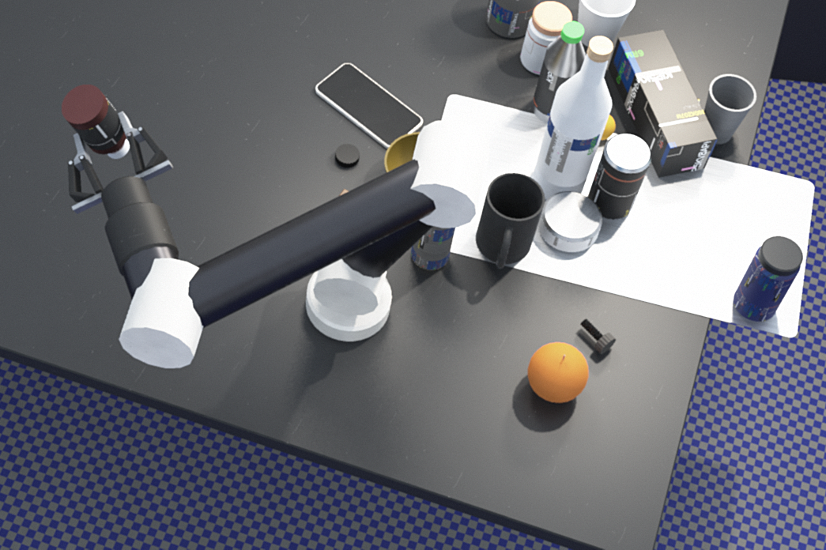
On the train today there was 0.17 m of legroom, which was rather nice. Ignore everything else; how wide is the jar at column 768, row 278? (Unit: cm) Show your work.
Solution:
Depth ~ 217.9 cm
Opposite edges: (748, 267), (788, 289)
Span in the image = sqrt((788 - 748)**2 + (289 - 267)**2) = 46 px
Focal length ~ 1650 px
True span = depth * span in the image / focal length = 217.9 * 46 / 1650 = 6.1 cm
